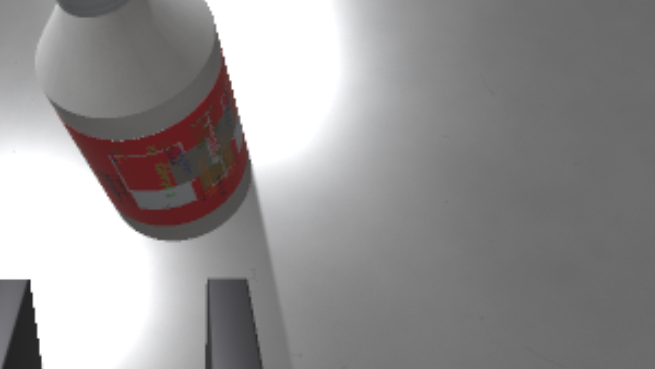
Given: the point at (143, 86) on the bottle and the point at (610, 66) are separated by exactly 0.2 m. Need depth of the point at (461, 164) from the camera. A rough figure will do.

0.3 m.

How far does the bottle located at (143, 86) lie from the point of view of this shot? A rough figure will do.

0.21 m.

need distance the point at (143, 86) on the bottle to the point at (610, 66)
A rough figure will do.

0.2 m.

